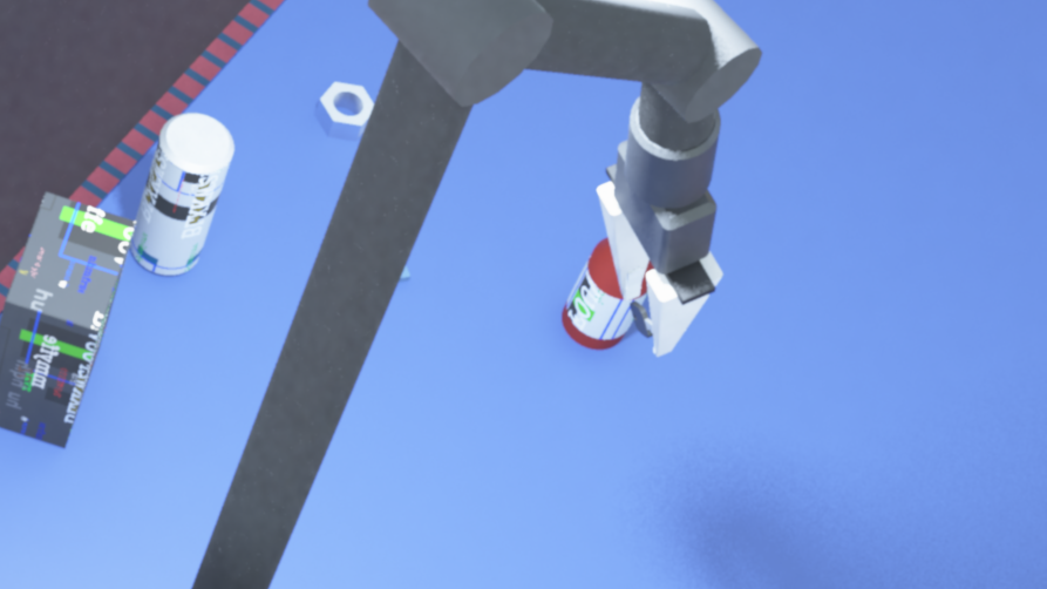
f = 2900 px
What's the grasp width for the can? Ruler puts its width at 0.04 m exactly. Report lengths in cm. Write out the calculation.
Real size = 4.0 cm (given)
There's nothing to calculate: the width is 4.0 cm.
